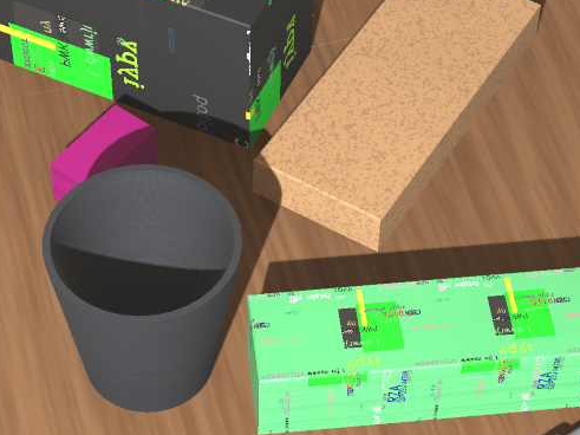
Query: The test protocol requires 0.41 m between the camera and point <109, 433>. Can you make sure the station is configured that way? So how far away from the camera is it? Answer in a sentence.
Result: It's roughly 0.773 m from the lens.
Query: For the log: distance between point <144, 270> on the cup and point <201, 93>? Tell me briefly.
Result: Around 0.099 m.
